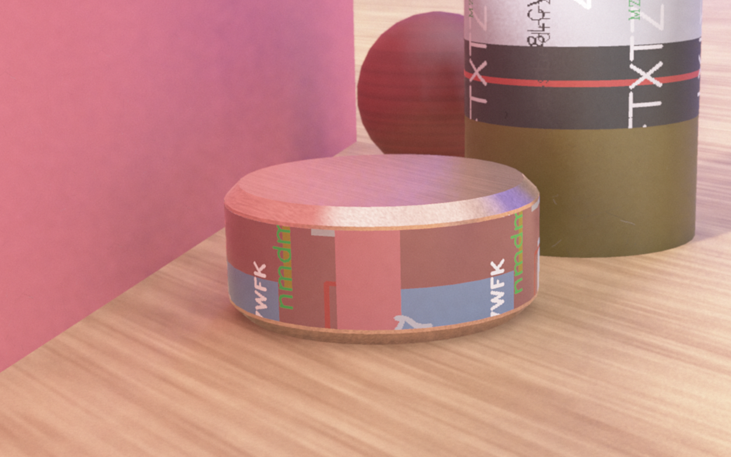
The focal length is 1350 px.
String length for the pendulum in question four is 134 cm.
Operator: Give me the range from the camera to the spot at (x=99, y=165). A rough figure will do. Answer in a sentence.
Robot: Measured from the camera, the spot at (x=99, y=165) is 37 cm away.
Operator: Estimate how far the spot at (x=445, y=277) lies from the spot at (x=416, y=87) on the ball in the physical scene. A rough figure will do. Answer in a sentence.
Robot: From the spot at (x=416, y=87) on the ball to the spot at (x=445, y=277) it is 21 cm.
